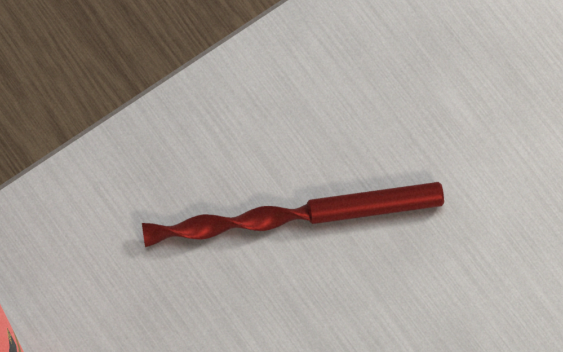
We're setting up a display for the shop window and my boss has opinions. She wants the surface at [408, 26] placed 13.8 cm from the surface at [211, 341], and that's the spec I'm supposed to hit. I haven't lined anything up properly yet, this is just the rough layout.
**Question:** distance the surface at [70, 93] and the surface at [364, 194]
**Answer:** About 77.6 cm

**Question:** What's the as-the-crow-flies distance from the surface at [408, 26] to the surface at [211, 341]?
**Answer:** About 11.2 cm

